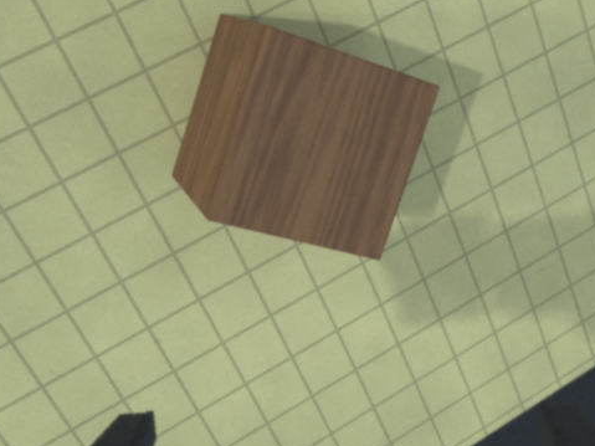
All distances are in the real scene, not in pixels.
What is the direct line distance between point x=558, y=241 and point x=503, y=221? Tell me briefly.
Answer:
Roughly 28 millimetres.
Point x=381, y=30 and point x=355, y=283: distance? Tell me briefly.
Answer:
About 88 millimetres, straight-line.
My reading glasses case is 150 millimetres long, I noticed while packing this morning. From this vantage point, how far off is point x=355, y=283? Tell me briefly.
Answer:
Roughly 299 millimetres from the viewpoint.
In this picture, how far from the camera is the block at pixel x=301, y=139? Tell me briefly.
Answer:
Roughly 222 millimetres.
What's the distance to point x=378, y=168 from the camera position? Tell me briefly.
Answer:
Its depth is about 231 millimetres.
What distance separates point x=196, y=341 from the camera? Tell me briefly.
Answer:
Looks like 286 millimetres.
